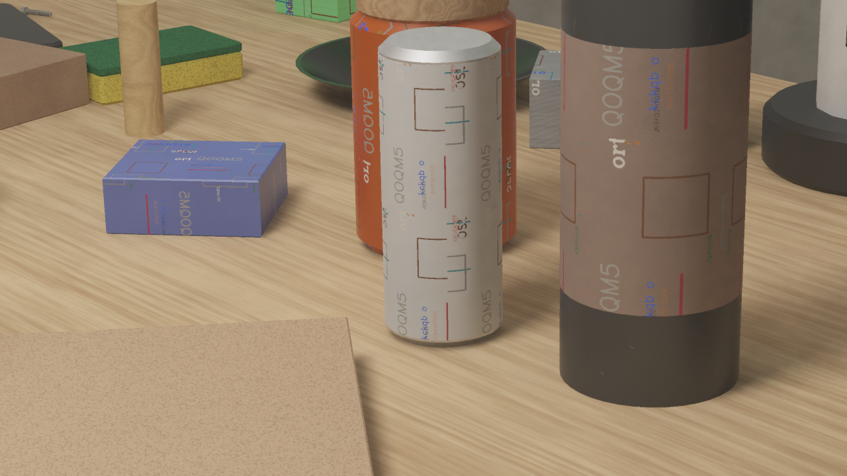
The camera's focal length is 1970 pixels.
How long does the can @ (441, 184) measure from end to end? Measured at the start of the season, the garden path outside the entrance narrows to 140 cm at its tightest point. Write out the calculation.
Distance from the camera ≈ 85.7 cm
Opposite edges: (439, 26), (441, 346)
Size in the image = √((441 - 439)² + (346 - 26)²) = 320 px
Actual size = distance from the camera × size in the image / focal length = 85.7 × 320 / 1970 = 13.9 cm
